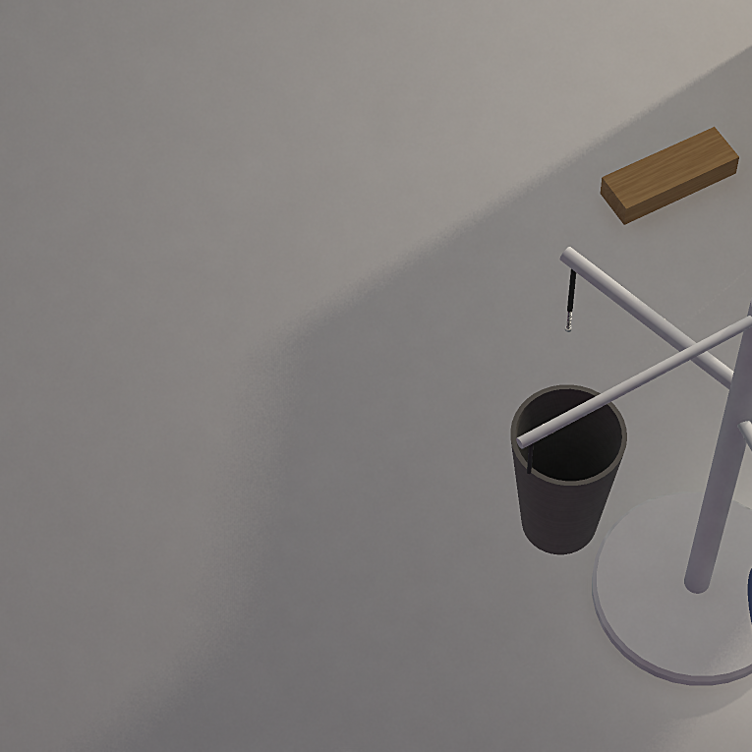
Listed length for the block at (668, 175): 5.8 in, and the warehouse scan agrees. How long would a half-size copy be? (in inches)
2.9 in.
